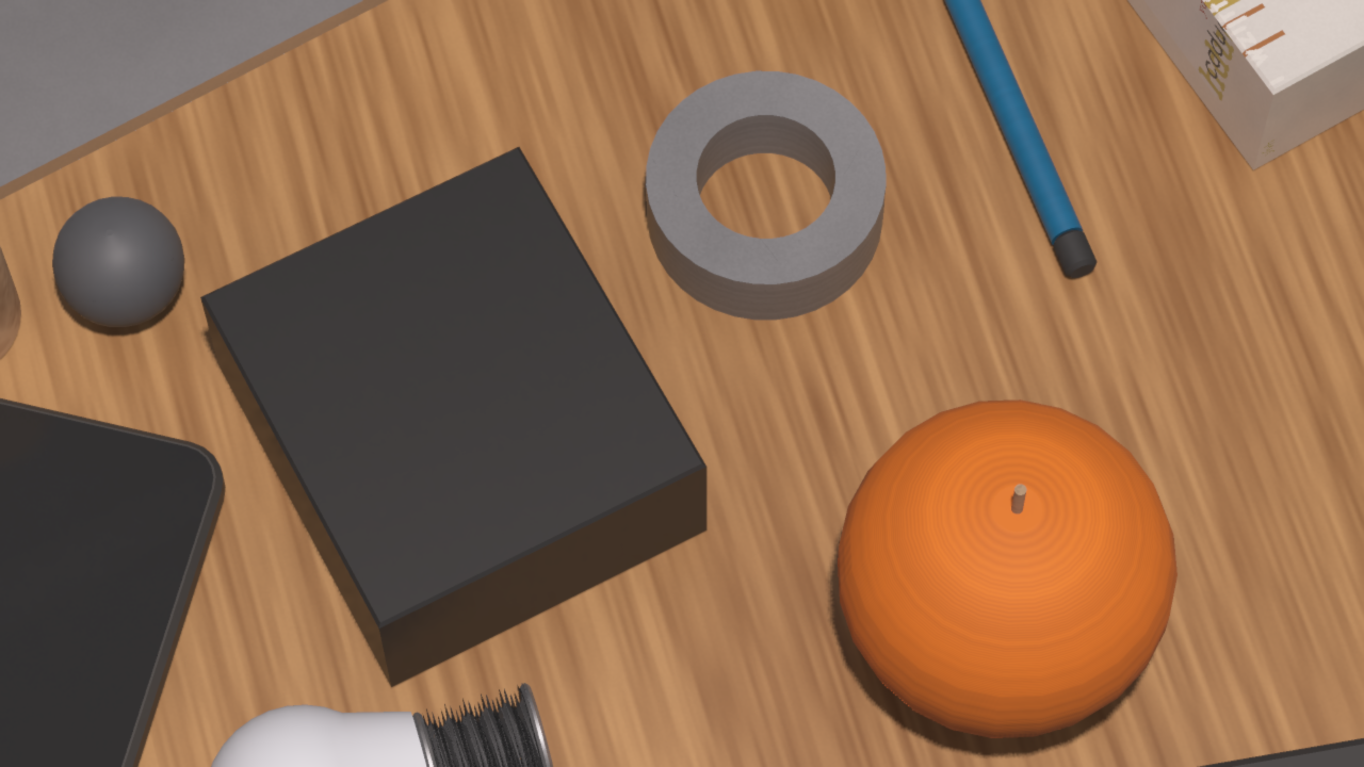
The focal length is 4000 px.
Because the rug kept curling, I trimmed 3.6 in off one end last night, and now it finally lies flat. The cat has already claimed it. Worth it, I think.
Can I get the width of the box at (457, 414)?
About 3.3 in
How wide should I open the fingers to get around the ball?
About 1.2 in
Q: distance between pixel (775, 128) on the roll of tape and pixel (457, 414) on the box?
About 4.4 in
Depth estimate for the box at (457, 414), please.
About 34.4 in
